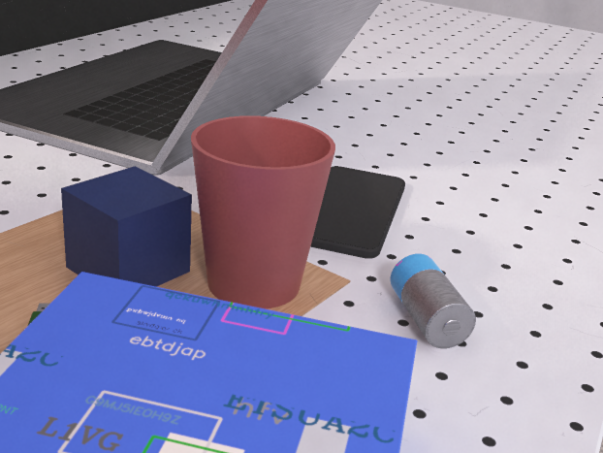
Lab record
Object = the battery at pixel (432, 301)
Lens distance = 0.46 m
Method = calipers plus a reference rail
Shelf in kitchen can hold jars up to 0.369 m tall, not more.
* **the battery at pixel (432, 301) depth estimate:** 0.46 m
